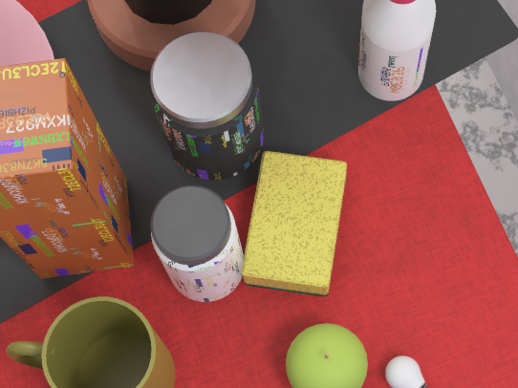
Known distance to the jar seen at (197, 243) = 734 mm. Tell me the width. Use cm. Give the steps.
Depth = 73.4 cm (your figure)
Opposite edges: (162, 261), (235, 224)
Apparent span = sqrt((235 - 162)^2 + (261 - 224)^2) = 82 px
Focal length: about 1040 px
Actual span = depth * apparent span / focal length = 73.4 * 82 / 1040 = 5.8 cm
